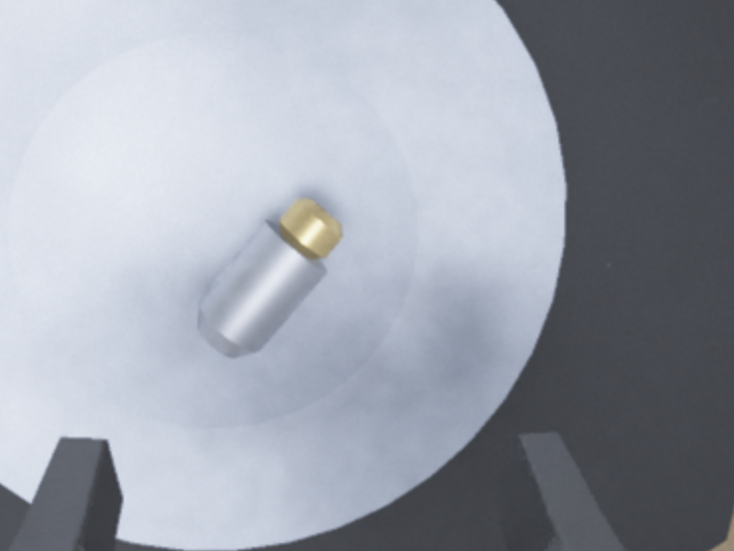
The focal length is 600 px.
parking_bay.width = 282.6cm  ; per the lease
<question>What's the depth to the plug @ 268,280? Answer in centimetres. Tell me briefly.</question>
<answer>The camera is separated from the plug @ 268,280 by 17.6cm.</answer>
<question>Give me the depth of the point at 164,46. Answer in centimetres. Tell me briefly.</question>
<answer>The camera is separated from the point at 164,46 by 17cm.</answer>
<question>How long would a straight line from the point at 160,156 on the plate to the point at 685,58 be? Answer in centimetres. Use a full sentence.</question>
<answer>Going straight from the point at 160,156 on the plate to the point at 685,58 covers 21cm.</answer>
